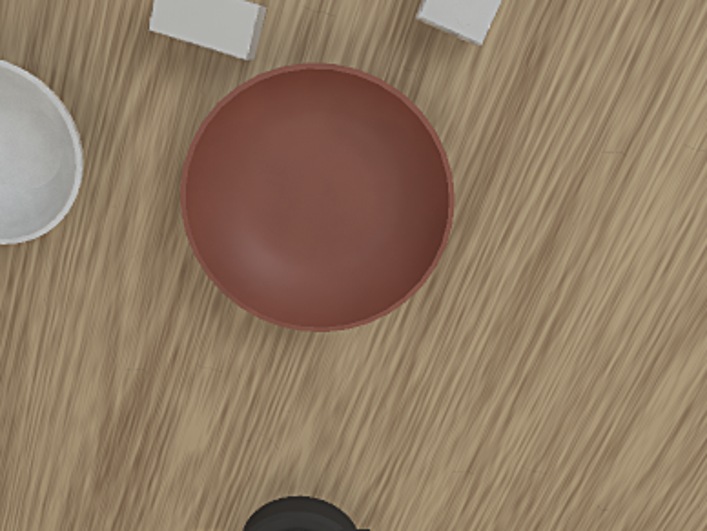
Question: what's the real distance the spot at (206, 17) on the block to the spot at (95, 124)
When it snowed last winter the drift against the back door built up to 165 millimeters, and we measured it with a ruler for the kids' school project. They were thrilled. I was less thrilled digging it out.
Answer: 102 millimeters.

